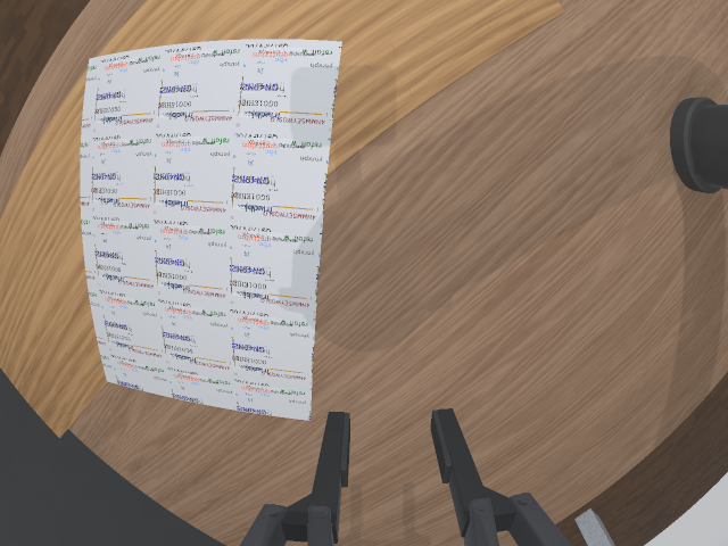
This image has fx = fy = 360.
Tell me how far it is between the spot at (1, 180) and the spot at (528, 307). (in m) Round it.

Around 0.51 m.

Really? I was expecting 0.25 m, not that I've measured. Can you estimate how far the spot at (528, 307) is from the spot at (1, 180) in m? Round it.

Around 0.51 m.

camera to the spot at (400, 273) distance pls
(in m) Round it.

Around 0.26 m.

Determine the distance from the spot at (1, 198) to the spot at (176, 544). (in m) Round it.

Around 0.6 m.

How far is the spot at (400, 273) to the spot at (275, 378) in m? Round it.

Around 0.13 m.

